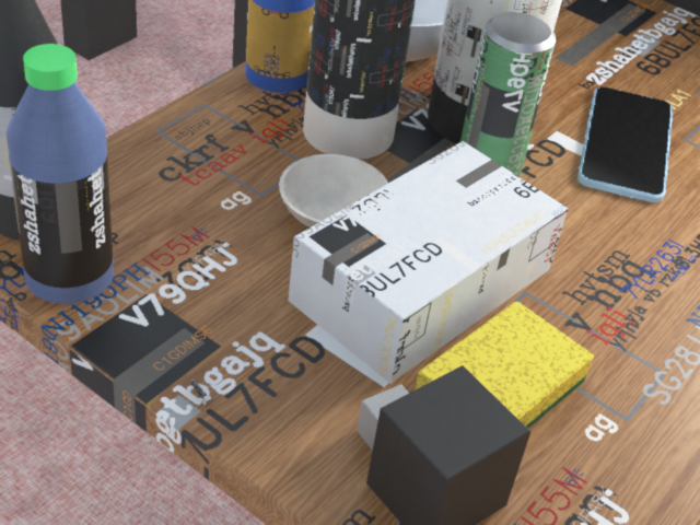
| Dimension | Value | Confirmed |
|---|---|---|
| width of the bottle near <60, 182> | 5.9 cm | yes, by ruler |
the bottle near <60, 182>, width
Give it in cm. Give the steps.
Physical size = 5.9 cm, as given
No estimate is needed, so the answer is 5.9 cm.
